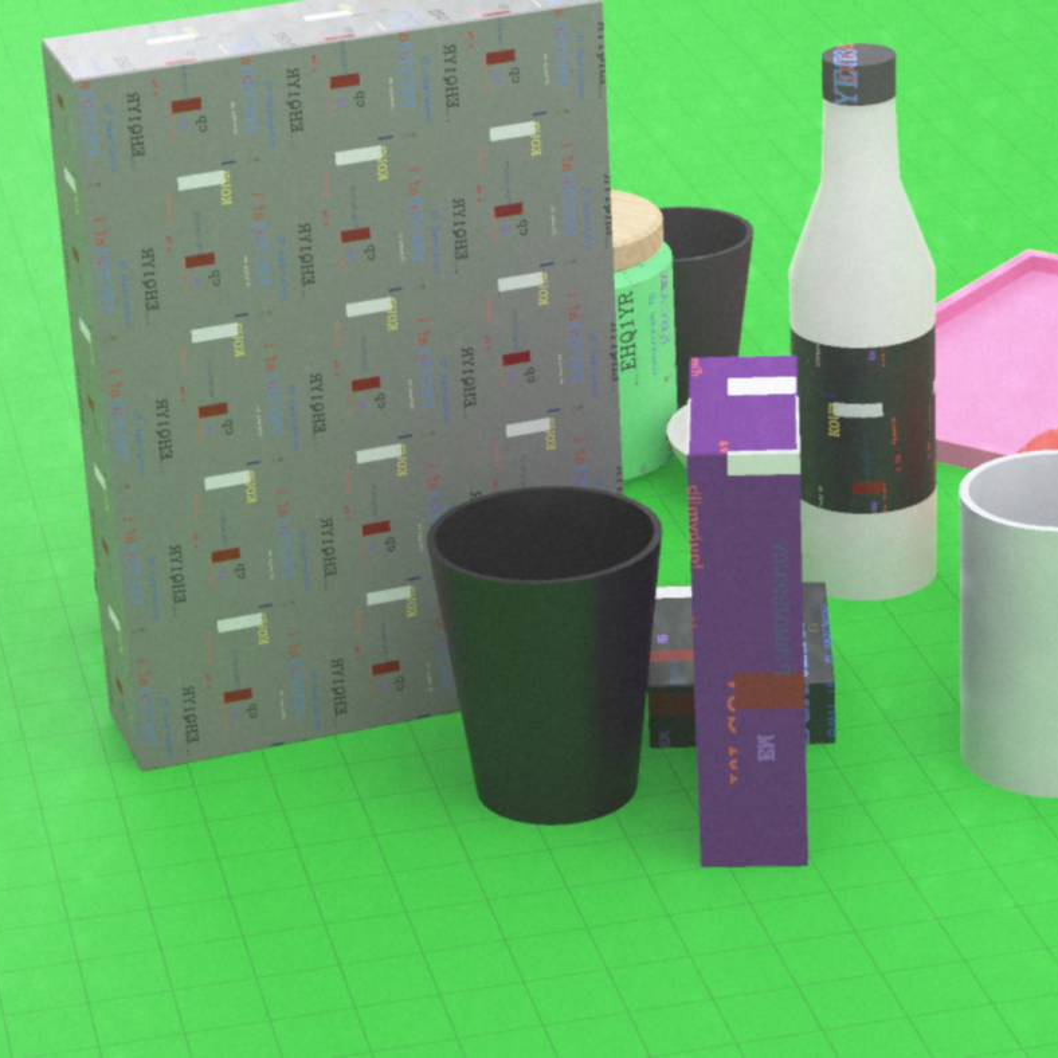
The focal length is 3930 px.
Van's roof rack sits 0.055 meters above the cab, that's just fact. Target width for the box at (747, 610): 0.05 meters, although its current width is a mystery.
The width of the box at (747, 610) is 0.04 meters.
